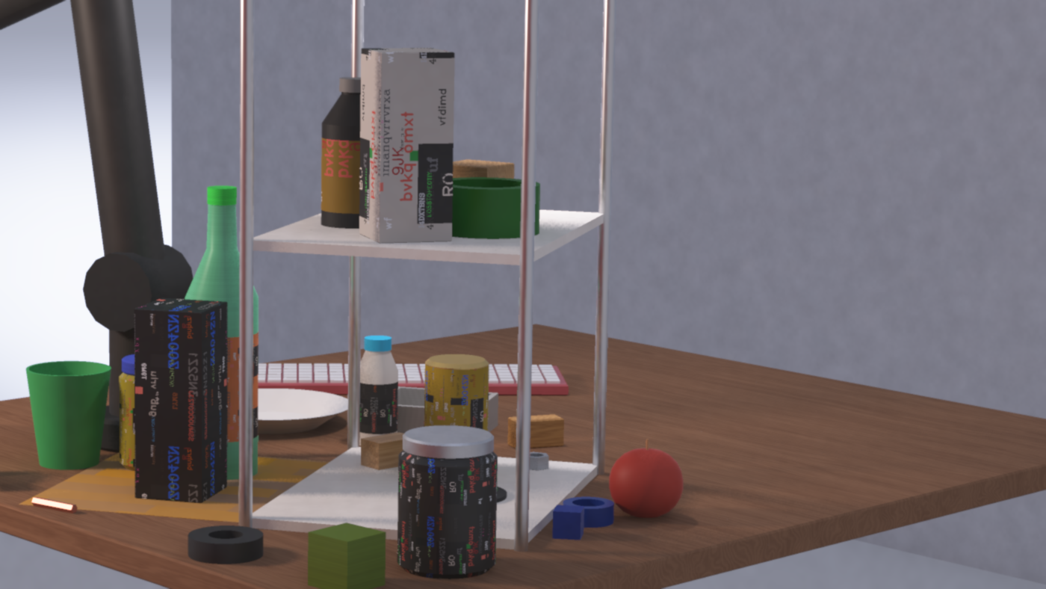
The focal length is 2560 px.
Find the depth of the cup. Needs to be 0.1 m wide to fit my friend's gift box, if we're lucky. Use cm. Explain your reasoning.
True size ≈ 7.5 cm
Edge pixels: (32, 415), (104, 415)
Size in the image = 104 - 32 = 72 px
Distance from the camera = focal length * true size / size in the image = 2560 * 7.5 / 72 = 266.7 cm
